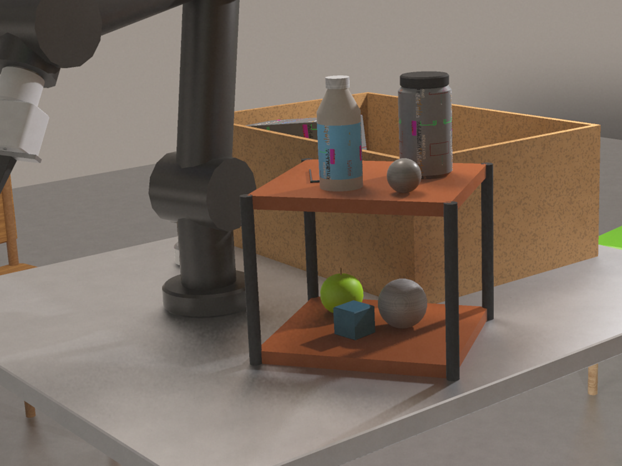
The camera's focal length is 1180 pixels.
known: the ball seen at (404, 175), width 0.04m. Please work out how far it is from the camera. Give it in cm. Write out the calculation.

Physical size ≈ 4.0 cm (as stated)
Edges: (387, 175), (420, 175)
Apparent size = 420 − 387 = 33 px
Distance from the camera = focal length × physical size ÷ apparent size = 1180 × 4.0 ÷ 33 = 143.0 cm
